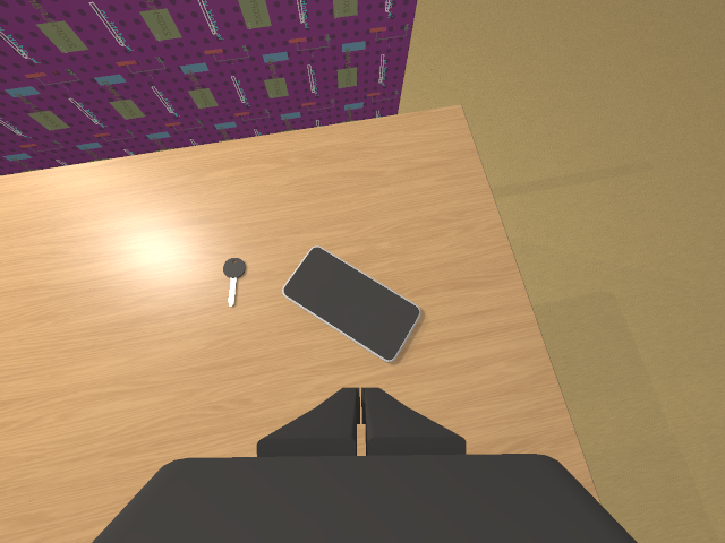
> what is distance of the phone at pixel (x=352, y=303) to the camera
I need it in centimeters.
About 36.5 cm
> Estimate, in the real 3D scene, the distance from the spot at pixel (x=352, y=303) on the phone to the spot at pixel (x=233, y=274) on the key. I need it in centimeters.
About 14.3 cm
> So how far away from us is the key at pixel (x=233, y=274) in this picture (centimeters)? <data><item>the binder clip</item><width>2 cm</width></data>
About 37.7 cm
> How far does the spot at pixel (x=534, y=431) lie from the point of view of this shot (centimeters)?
About 34.1 cm
